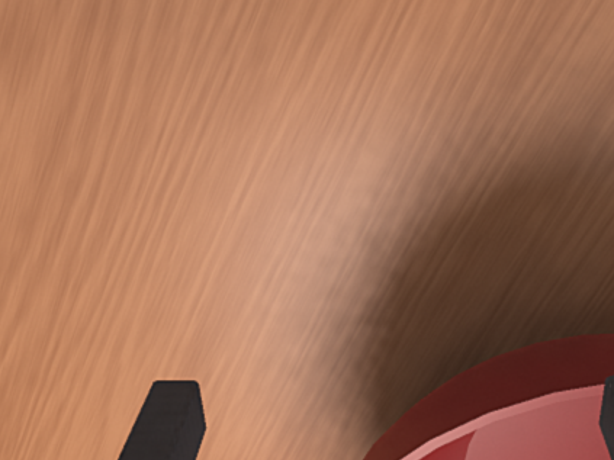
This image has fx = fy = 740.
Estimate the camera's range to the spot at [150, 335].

25.8 centimetres

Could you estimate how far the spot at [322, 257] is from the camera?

23.7 centimetres

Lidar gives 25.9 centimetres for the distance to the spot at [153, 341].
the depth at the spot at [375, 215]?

22.8 centimetres

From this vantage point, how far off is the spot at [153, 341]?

25.9 centimetres

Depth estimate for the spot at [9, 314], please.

25.9 centimetres

